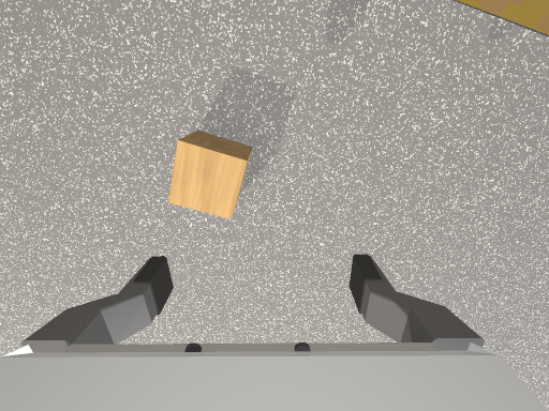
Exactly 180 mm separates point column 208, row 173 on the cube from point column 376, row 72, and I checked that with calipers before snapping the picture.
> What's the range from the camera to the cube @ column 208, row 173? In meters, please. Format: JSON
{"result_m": 0.213}
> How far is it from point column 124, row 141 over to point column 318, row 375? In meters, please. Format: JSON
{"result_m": 0.275}
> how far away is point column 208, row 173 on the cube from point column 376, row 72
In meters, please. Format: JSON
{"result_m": 0.18}
